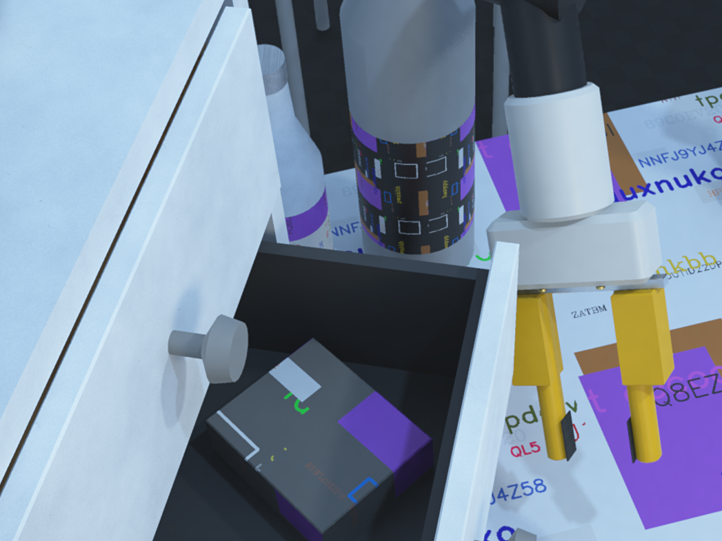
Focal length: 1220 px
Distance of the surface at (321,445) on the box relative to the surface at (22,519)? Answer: roughly 27 centimeters
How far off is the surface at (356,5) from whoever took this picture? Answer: roughly 77 centimeters
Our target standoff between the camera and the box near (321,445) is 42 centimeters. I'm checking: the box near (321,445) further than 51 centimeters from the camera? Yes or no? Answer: yes
